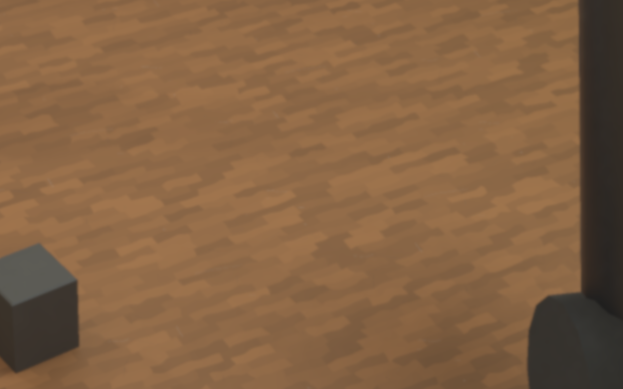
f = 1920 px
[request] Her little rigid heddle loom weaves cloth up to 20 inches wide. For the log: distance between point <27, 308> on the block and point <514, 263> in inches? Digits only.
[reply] 13.8
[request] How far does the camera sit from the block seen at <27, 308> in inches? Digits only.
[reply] 47
